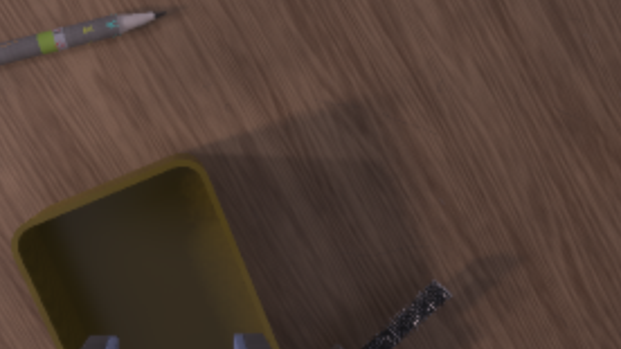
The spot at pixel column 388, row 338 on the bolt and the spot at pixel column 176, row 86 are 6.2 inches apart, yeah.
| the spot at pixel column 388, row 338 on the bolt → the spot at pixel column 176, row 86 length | 6.2 inches |
